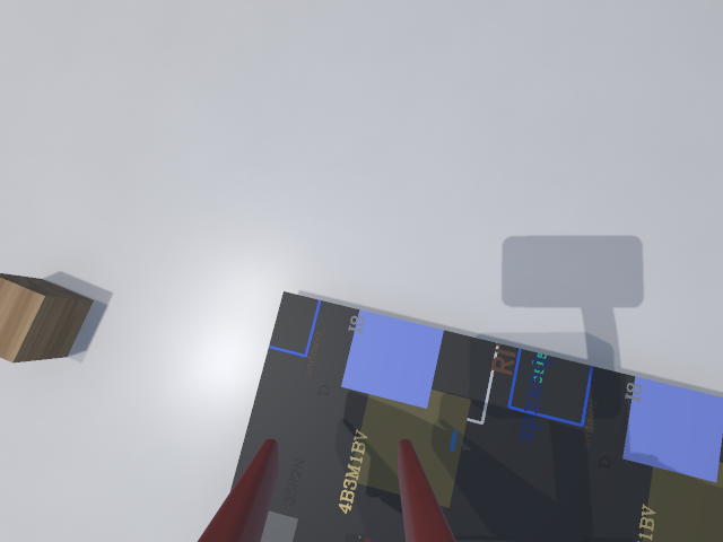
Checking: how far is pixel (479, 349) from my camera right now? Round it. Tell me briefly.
Close to 21 cm.
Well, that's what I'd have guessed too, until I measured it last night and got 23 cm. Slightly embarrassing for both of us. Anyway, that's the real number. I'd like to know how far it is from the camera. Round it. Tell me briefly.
23 cm from the camera.
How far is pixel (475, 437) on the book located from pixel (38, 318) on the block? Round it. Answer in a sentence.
It comes to 25 cm.
